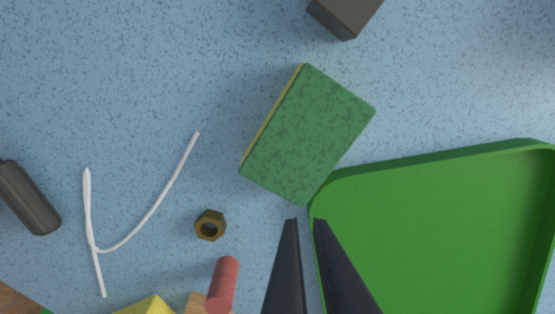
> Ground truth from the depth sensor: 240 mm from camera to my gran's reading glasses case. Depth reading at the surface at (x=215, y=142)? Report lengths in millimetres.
208
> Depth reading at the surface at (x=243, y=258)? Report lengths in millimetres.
255
